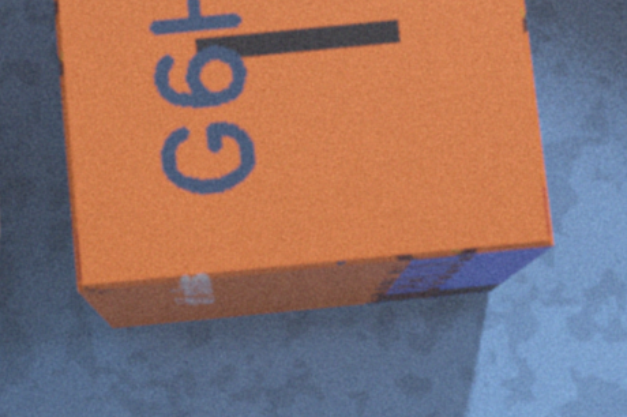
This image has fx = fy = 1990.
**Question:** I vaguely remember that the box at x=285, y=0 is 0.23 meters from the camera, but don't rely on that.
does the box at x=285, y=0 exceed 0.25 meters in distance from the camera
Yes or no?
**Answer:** yes

